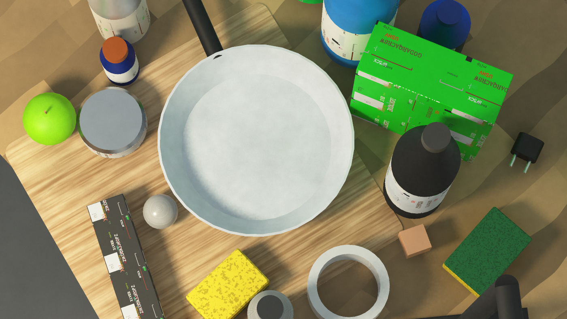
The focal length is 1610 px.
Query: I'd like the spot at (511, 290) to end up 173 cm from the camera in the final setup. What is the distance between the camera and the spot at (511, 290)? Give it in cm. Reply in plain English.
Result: The camera sees the spot at (511, 290) at a depth of 155 cm.
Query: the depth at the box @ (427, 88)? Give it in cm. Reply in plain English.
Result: The z-distance from the camera to the box @ (427, 88) is 179 cm.
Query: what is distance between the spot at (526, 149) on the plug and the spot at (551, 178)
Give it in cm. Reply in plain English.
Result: The distance from the spot at (526, 149) on the plug to the spot at (551, 178) is 5 cm.
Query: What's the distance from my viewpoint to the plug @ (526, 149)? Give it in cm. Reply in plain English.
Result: The z-distance from the camera to the plug @ (526, 149) is 197 cm.
